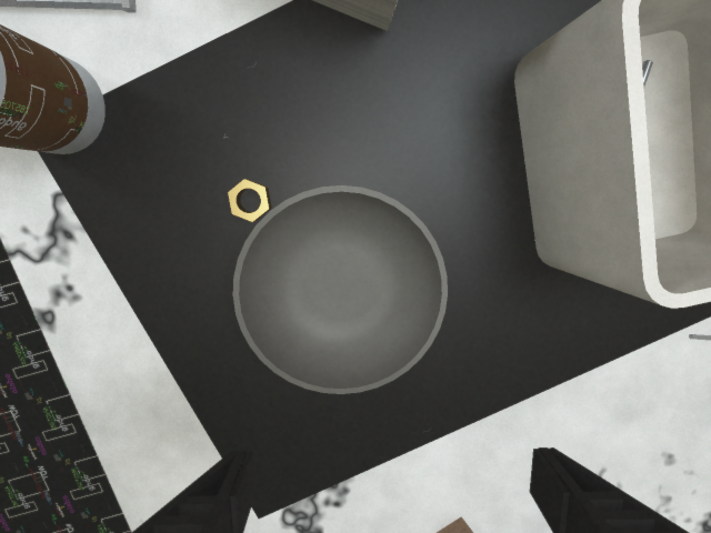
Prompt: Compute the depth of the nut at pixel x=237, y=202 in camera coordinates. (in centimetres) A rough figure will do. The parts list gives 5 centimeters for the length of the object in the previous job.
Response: 21 centimeters

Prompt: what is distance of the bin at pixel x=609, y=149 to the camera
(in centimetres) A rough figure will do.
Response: 16 centimeters

